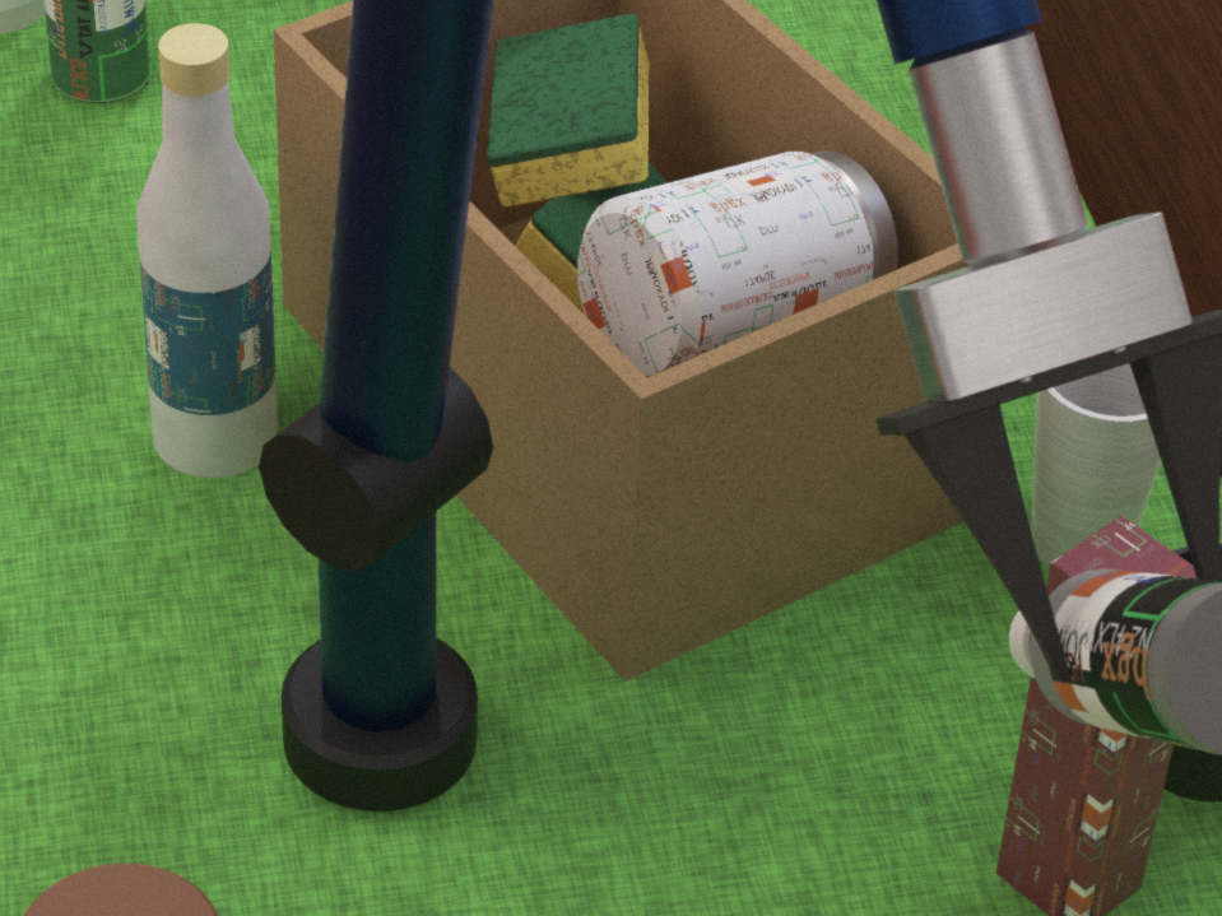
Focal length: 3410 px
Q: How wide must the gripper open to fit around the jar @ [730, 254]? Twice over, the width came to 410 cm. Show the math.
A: 410 cm can't be right, so I'll go by the picture.
Distance ≈ 148.5 cm
Edge pixels: (700, 174), (765, 326)
Size in the image = sqrt((765 - 700)^2 + (326 - 174)^2) = 165 px
Real size = distance * size in the image / focal length = 148.5 * 165 / 3410 = 7.2 cm
